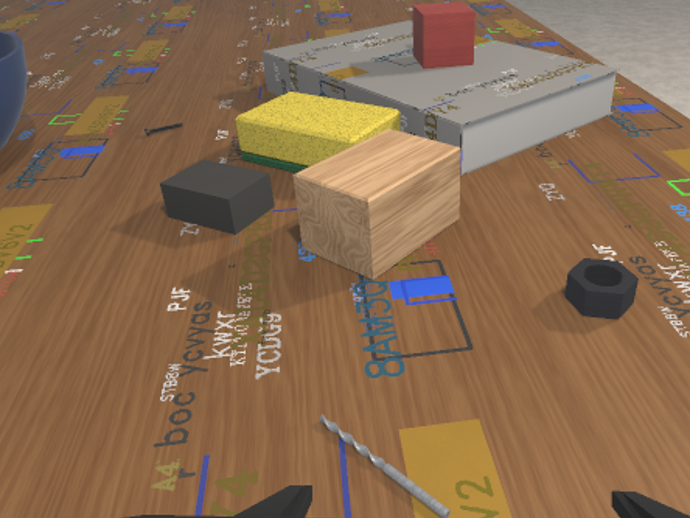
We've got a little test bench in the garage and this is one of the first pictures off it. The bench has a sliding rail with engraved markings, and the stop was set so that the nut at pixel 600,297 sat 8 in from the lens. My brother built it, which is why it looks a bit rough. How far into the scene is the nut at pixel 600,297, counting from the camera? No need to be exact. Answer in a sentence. The camera depth at the nut at pixel 600,297 is 8 in.
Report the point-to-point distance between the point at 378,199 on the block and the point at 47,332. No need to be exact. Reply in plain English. Straight-line distance, the point at 378,199 on the block to the point at 47,332: 5 in.
